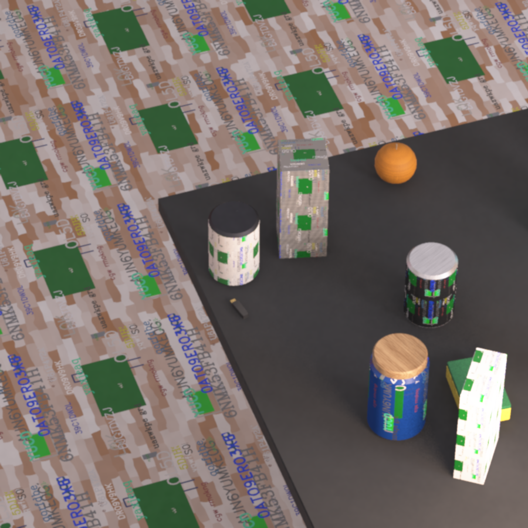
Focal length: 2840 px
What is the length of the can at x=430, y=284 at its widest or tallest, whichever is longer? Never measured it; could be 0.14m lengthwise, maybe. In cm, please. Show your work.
Distance from the camera ≈ 409.6 cm
Edge pixels: (426, 327), (433, 242)
Span in the image = √((433 - 426)² + (327 - 242)²) = 85 px
Actual span = distance from the camera × span in the image / focal length = 409.6 × 85 / 2840 = 12.3 cm
